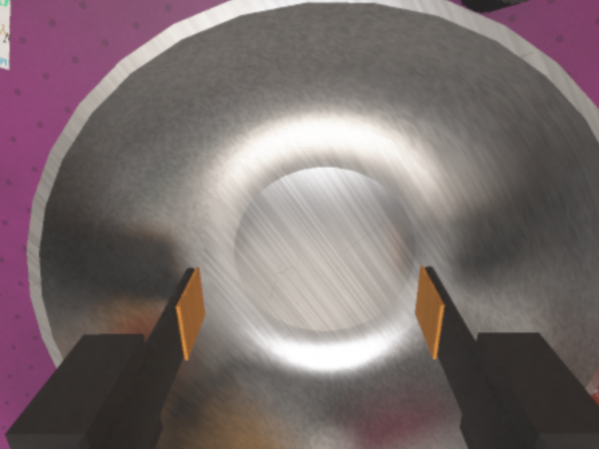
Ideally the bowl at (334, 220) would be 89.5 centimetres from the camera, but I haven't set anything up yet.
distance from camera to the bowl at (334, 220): 13.7 centimetres
